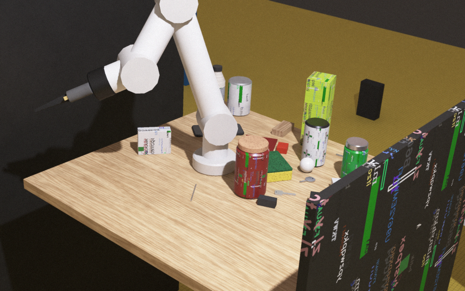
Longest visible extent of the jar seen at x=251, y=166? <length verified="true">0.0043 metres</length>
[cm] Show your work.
0.0043 metres can't be right, so I'll go by the picture.
Depth ≈ 162.6 cm
Opposite edges: (249, 198), (253, 135)
Size in the image = √((253 − 249)² + (198 − 135)²) = 63 px
Focal length ≈ 670 px
Real size = depth × size in the image / focal length = 162.6 × 63 / 670 = 15.3 cm
